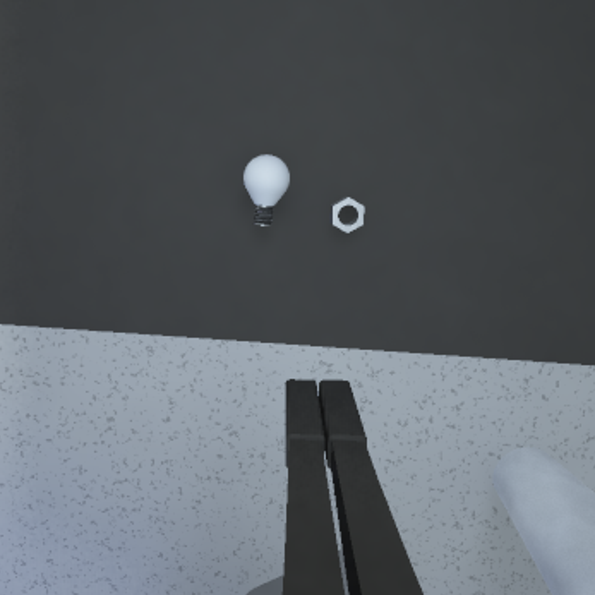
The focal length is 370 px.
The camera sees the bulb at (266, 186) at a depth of 7.8 inches.
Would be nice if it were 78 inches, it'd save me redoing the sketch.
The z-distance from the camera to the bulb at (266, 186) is 7.8 inches.
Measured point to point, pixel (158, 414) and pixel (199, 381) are 1.5 inches apart.
